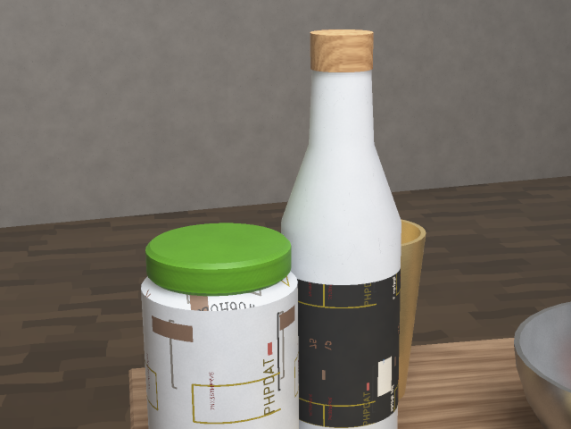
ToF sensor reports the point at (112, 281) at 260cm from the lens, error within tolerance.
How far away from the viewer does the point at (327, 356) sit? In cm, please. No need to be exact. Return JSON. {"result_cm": 44}
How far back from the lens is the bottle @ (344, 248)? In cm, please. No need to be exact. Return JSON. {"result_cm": 43}
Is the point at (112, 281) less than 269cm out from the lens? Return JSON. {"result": true}
